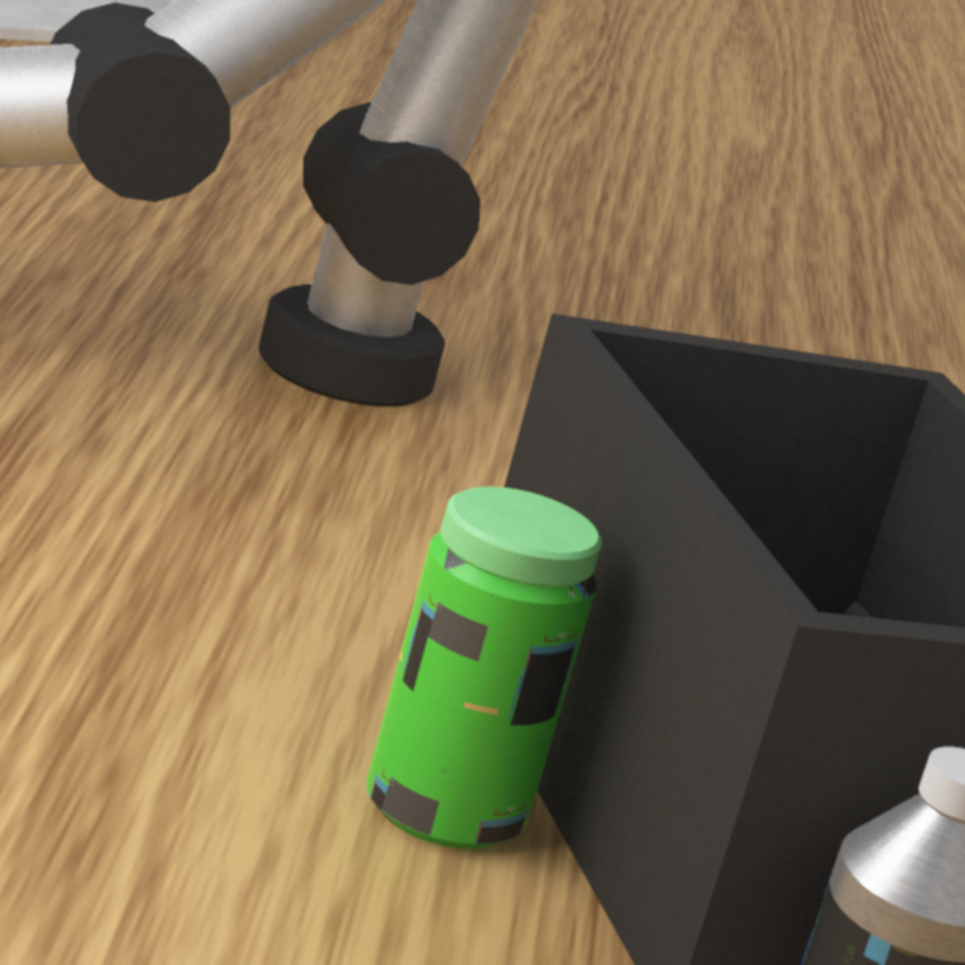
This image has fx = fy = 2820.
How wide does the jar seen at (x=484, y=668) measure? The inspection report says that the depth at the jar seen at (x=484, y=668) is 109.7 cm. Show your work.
Depth ~ 109.7 cm (as stated)
Edge pixels: (403, 646), (564, 690)
Apparent size = sqrt((564 - 403)**2 + (690 - 646)**2) = 167 px
True size = depth * apparent size / focal length = 109.7 * 167 / 2820 = 6.5 cm
